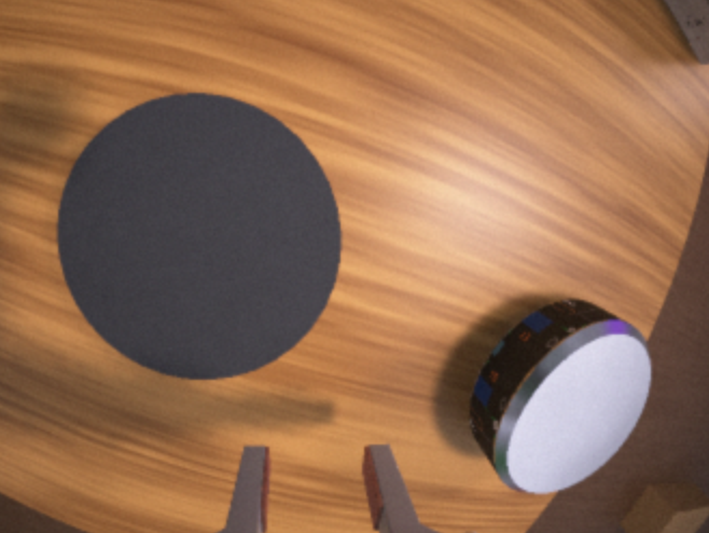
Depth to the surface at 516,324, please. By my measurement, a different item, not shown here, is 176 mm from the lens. approx. 164 mm
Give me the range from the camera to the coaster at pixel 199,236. approx. 134 mm
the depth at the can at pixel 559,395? approx. 141 mm
